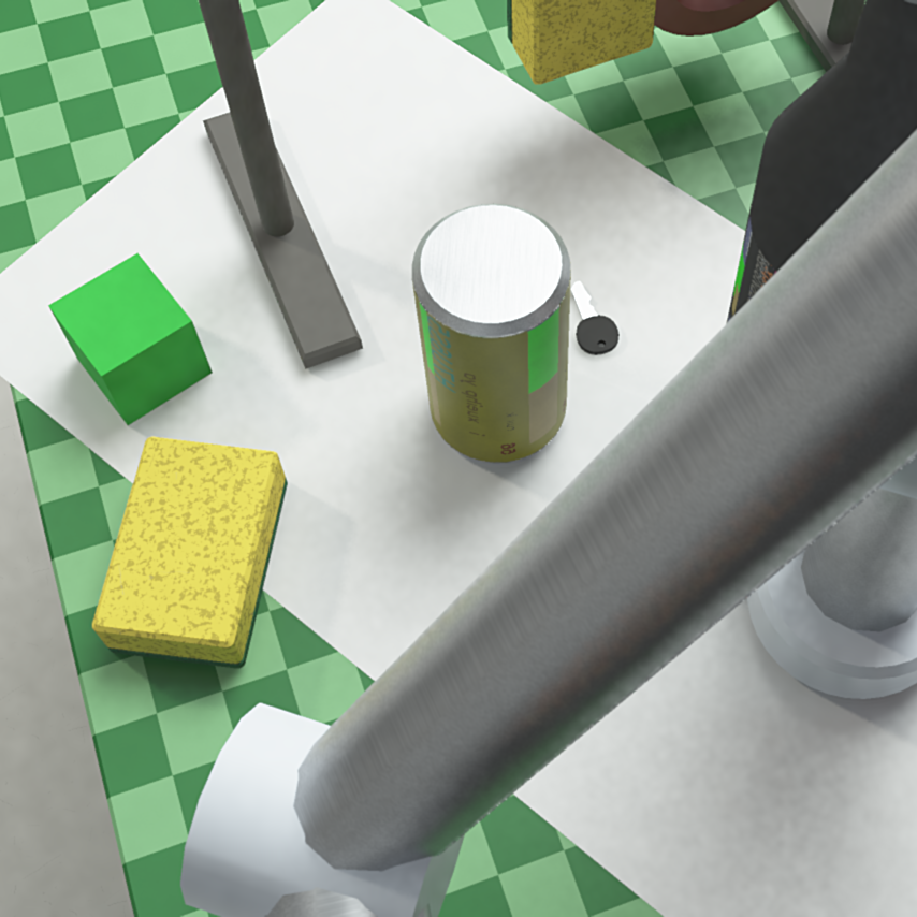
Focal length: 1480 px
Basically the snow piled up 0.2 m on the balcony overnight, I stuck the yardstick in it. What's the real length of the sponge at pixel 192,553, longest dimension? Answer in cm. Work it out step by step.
Depth ≈ 65.8 cm
Opposite edges: (165, 658), (215, 445)
Span in the image = √((215 - 165)² + (658 - 445)²) = 219 px
Actual span = depth × span in the image / focal length = 65.8 × 219 / 1480 = 9.7 cm
